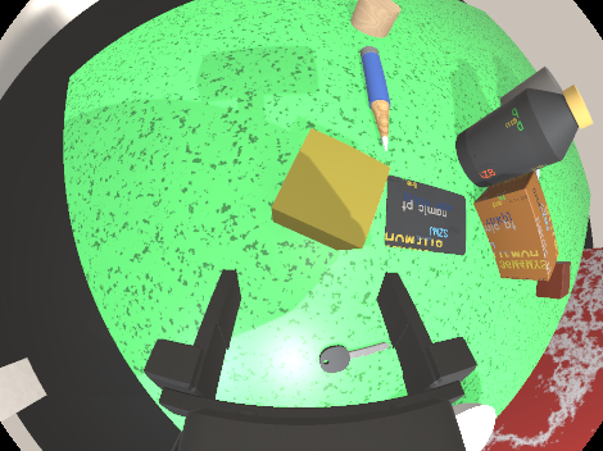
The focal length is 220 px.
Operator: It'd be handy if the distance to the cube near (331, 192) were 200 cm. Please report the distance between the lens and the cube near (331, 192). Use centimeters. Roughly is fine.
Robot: approximately 10 cm
